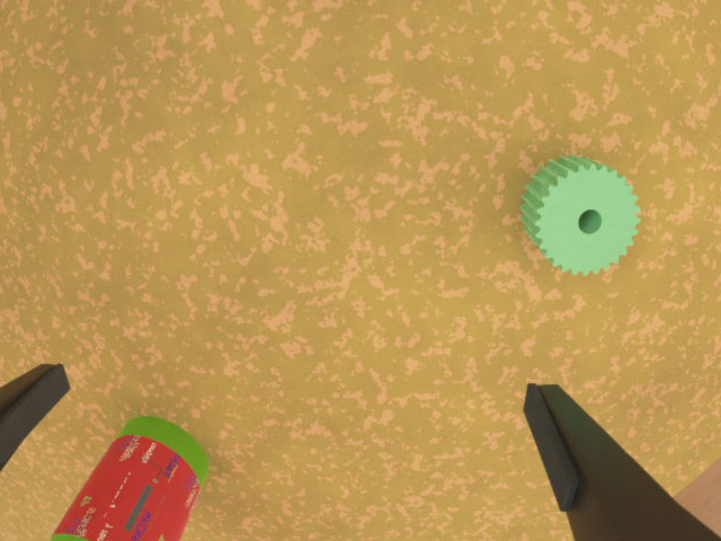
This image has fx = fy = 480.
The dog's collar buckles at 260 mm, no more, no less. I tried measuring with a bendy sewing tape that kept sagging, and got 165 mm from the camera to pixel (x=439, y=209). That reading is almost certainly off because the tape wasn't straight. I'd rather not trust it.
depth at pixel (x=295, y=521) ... 232 mm
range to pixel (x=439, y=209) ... 166 mm
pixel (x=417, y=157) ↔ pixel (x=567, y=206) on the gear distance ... 53 mm
